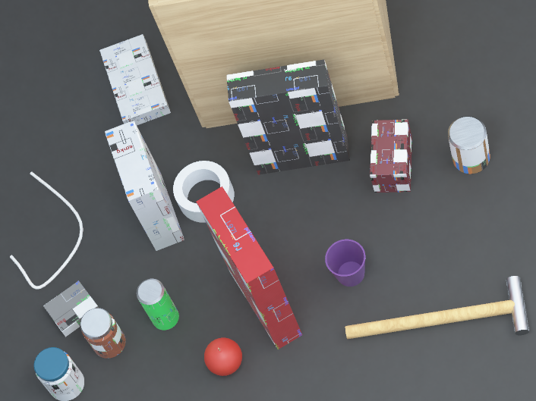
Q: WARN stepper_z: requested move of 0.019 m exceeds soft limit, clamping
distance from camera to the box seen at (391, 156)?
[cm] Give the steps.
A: True span ≈ 8.0 cm
Opposite edges: (370, 155), (411, 156)
Span in the image = √((411 − 370)² + (156 − 155)²) = 41 px
Focal length ≈ 1850 px
Depth = focal length × true span ÷ span in the image = 1850 × 8.0 ÷ 41 = 361.0 cm
